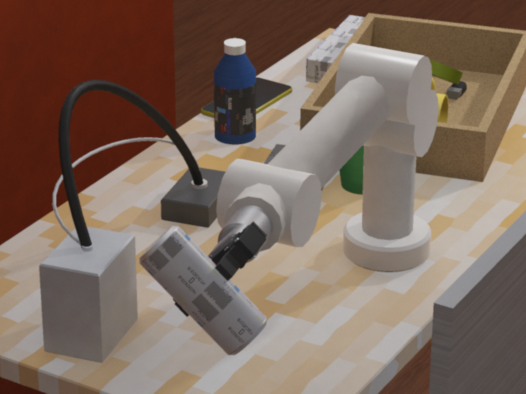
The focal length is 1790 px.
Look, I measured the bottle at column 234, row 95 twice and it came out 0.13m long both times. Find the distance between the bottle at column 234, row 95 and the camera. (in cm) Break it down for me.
Actual size ≈ 13.0 cm (from the question)
Opposite edges: (234, 39), (234, 144)
Size in pixels = 144 − 39 = 105 px
Depth = focal length × actual size / size in pixels = 1790 × 13.0 / 105 = 221.6 cm
